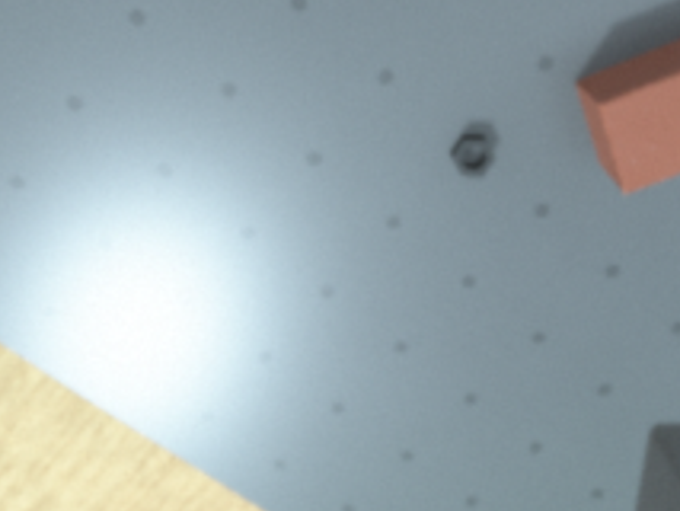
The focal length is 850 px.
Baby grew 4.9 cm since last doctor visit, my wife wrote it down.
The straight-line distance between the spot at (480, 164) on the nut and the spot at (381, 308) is 8.3 cm.
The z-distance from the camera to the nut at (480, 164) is 36.4 cm.
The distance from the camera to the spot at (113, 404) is 42.1 cm.
